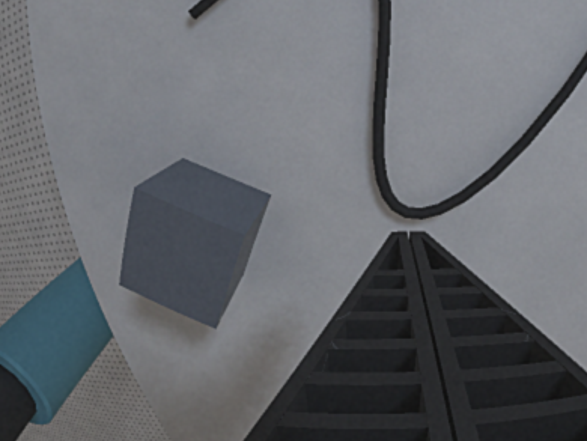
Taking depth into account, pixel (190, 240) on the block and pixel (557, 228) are 17.7 cm apart.
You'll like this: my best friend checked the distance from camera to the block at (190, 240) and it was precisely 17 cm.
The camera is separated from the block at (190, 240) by 17 cm.
